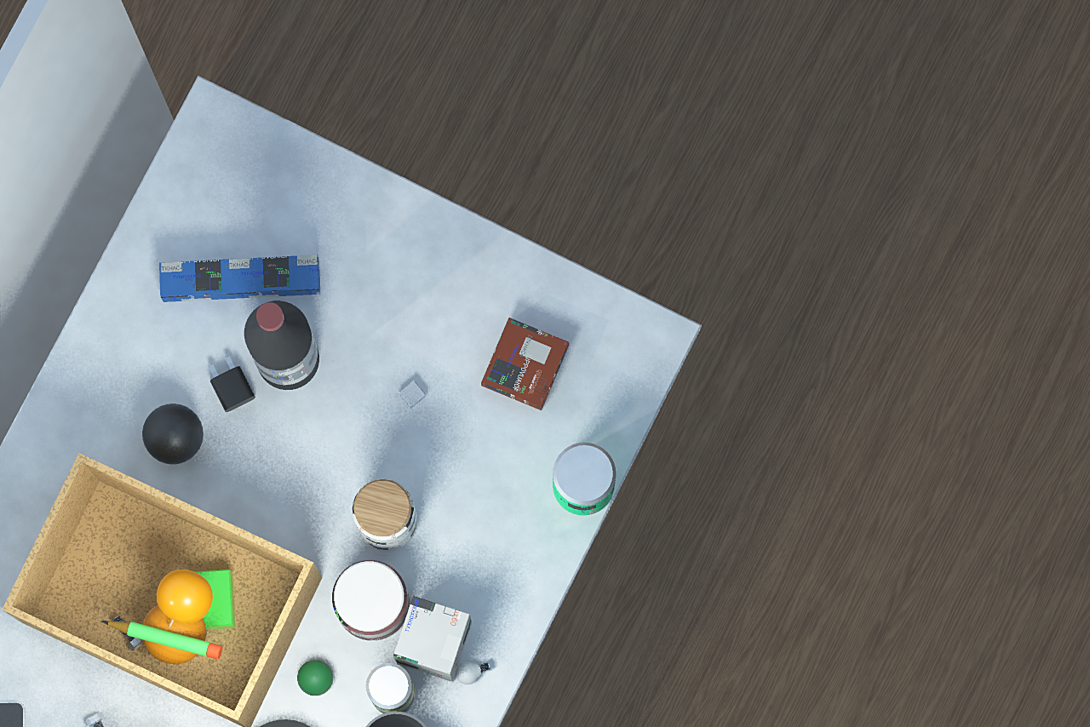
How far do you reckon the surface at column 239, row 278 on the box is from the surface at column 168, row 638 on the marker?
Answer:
The 3D distance between the surface at column 239, row 278 on the box and the surface at column 168, row 638 on the marker comes to 0.45 m.
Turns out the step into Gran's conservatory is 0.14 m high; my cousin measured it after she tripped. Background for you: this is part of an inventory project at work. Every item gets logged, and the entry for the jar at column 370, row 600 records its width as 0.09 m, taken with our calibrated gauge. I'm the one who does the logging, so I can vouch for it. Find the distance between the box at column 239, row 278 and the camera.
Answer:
Along the camera's viewing axis, the box at column 239, row 278 is 4.61 m out.
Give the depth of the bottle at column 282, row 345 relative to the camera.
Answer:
The depth of the bottle at column 282, row 345 is 4.4 m.
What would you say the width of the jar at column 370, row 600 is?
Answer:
The width across the jar at column 370, row 600 works out to 0.09 m.
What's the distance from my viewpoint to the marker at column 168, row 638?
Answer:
The depth of the marker at column 168, row 638 is 4.45 m.
